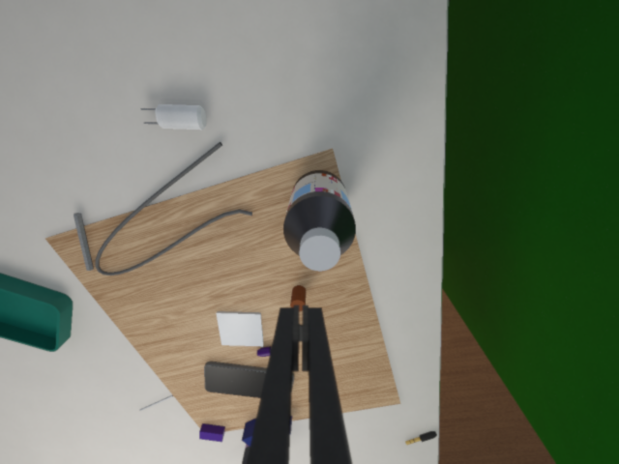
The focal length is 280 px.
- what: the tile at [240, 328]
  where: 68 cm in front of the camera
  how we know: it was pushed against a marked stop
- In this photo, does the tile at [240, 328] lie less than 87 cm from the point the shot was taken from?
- yes
